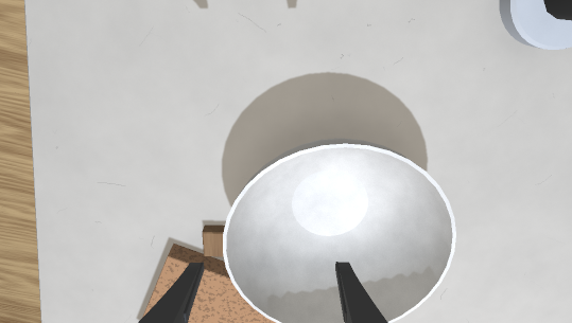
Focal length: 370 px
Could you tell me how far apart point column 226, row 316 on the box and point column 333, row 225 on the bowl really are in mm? 160
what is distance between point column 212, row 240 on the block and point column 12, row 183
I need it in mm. 1068
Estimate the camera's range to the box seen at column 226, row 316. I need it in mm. 416
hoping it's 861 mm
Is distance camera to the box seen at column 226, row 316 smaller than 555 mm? Yes.
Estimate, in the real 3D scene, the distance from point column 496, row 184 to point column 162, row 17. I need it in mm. 353
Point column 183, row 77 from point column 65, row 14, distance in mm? 107
